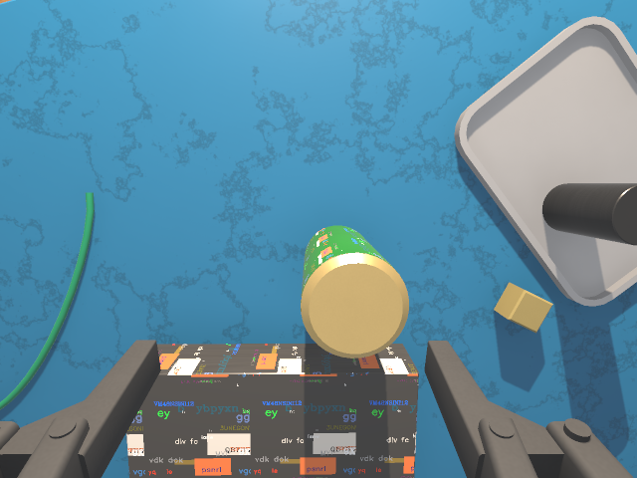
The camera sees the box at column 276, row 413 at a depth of 0.282 m.
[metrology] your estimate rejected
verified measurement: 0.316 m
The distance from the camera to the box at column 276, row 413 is 0.316 m.
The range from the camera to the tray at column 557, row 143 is 0.346 m.
